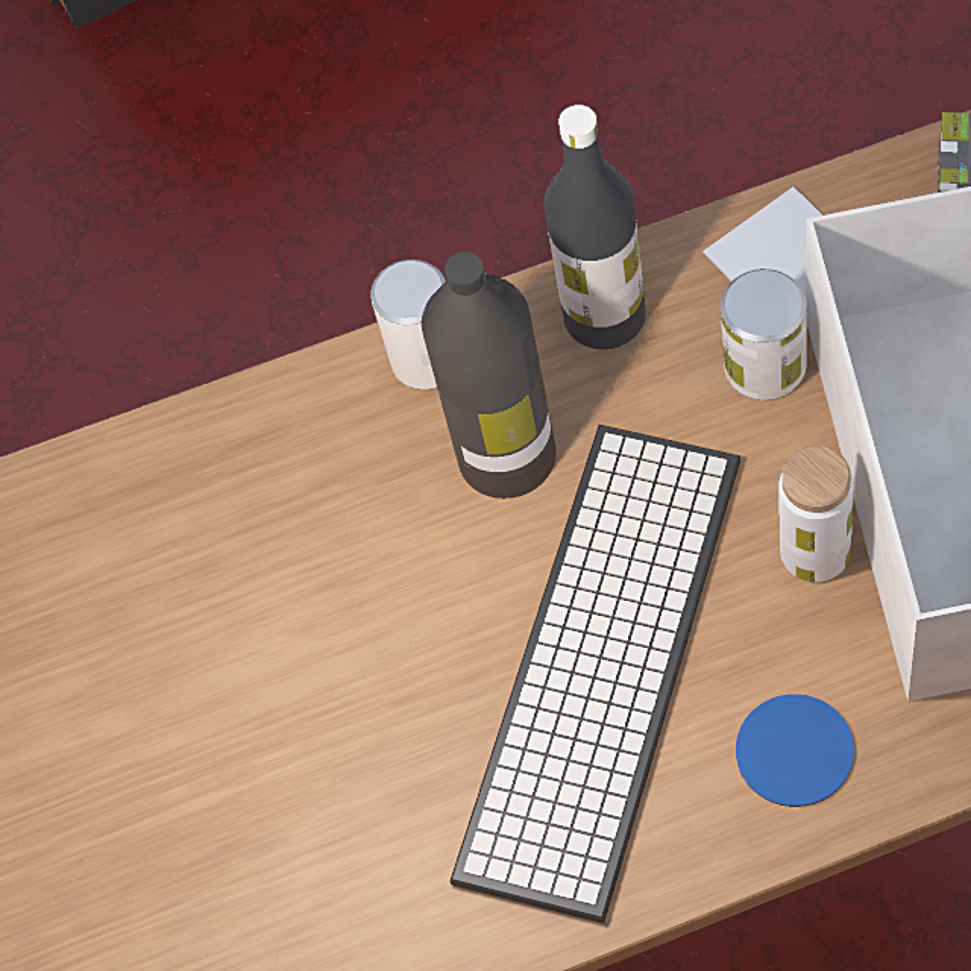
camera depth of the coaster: 2.02 m.
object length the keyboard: 0.43 m.
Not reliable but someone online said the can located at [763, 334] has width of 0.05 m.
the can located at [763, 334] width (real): 0.07 m.
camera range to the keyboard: 2.04 m.
